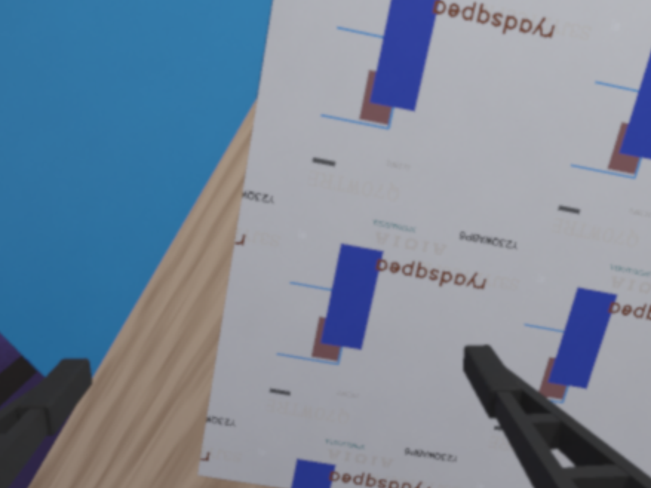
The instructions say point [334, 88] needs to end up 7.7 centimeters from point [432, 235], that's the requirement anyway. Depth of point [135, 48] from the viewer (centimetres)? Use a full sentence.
Point [135, 48] is at a depth of 19.6 cm.
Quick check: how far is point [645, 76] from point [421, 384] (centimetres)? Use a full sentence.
The segment joining point [645, 76] and point [421, 384] has a length of 14.2 cm.
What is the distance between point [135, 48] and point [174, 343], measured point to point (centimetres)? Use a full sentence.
Measured point to point, point [135, 48] and point [174, 343] are 11.1 cm apart.
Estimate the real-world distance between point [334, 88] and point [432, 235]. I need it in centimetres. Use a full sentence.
In the real scene, point [334, 88] and point [432, 235] are separated by 6.5 cm, point to point.
